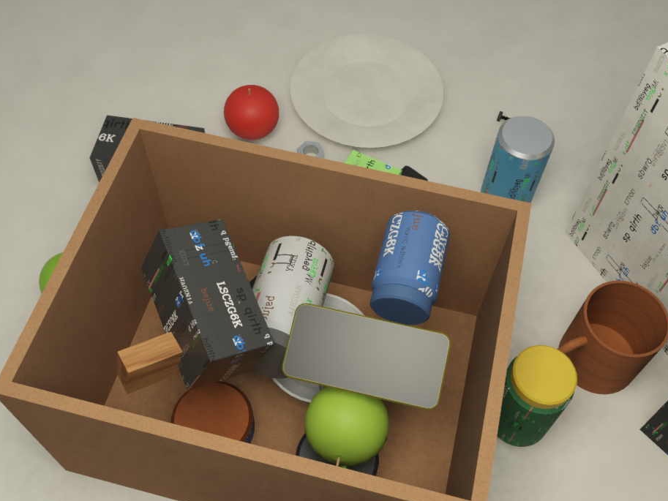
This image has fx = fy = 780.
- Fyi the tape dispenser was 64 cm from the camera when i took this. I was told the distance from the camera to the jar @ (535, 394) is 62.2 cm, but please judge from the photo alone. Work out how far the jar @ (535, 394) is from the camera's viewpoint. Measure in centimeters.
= 73.6
